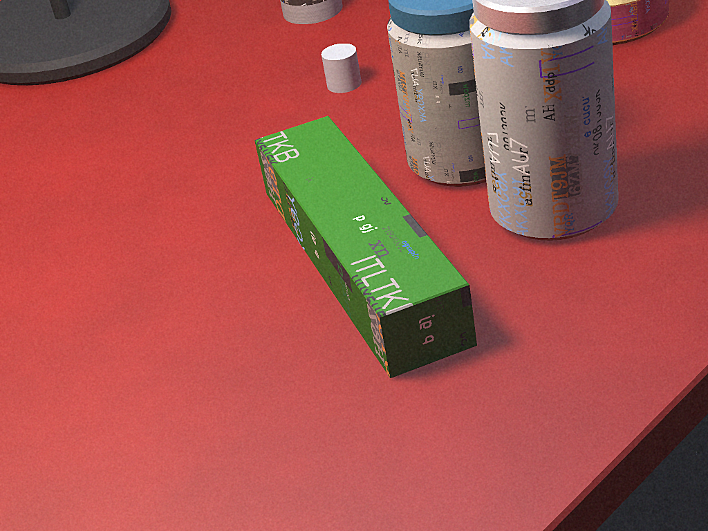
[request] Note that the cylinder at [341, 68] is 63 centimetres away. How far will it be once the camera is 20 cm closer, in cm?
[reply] 43
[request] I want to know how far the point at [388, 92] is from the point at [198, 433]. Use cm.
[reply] 23.6
